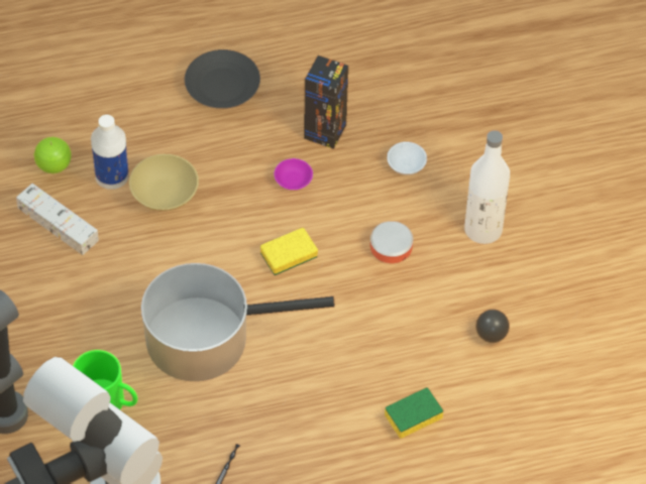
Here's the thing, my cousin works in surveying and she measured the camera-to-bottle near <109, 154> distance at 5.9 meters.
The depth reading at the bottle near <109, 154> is 5.9 meters.
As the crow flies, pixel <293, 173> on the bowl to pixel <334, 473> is 0.9 meters.
